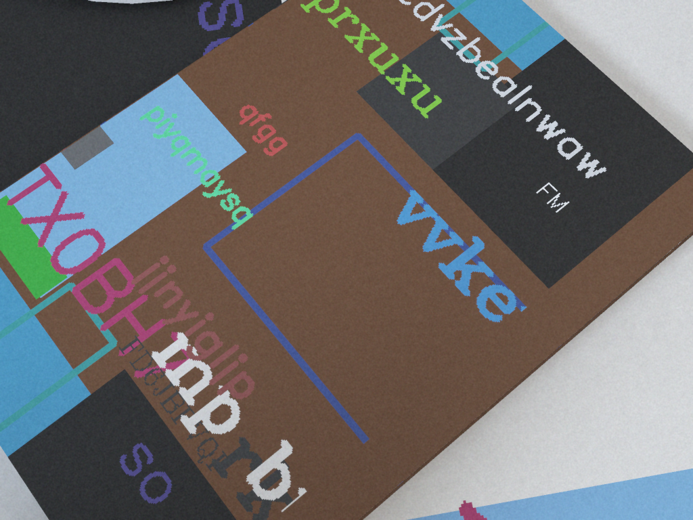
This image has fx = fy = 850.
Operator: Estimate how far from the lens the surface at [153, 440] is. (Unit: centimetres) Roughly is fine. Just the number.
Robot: 21
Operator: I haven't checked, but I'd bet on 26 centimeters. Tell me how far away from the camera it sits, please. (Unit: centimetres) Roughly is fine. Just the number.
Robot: 21
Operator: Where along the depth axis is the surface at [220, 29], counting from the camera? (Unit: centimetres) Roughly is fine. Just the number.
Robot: 26
